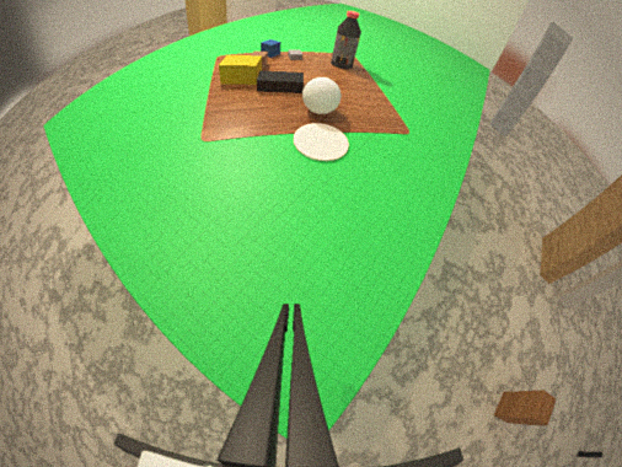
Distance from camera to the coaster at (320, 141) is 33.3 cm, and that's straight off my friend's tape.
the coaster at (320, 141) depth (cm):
33.3
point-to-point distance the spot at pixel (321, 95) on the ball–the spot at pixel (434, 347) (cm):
78.1
